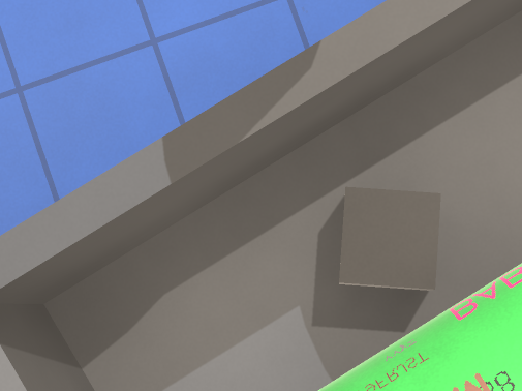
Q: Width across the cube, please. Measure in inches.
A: 0.9
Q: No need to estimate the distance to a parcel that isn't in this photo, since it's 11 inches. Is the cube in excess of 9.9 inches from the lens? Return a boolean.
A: True
